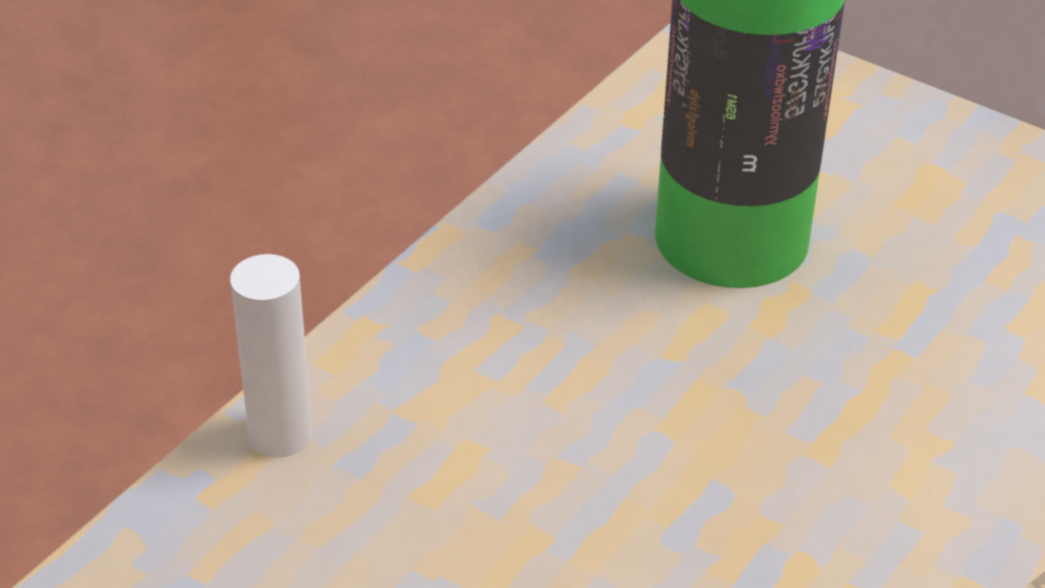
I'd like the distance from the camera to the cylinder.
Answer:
641 mm
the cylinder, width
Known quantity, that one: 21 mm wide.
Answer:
21 mm
